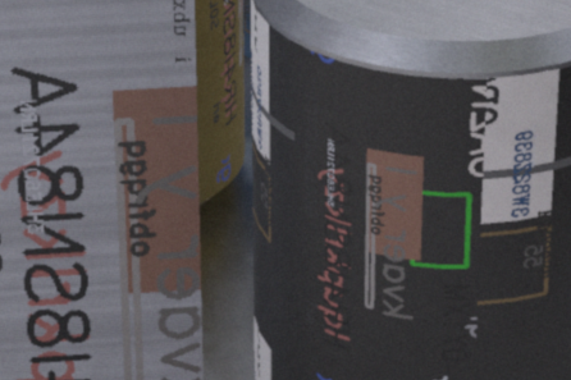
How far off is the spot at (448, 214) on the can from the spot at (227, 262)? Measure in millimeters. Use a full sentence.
The vector from the spot at (448, 214) on the can to the spot at (227, 262) has a length of 143 millimeters.
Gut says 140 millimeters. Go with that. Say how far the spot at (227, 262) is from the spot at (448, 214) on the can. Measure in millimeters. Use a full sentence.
From the spot at (448, 214) on the can to the spot at (227, 262) it is 143 millimeters.
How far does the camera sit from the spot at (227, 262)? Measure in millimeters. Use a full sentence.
The spot at (227, 262) has a depth from the camera of 551 millimeters.
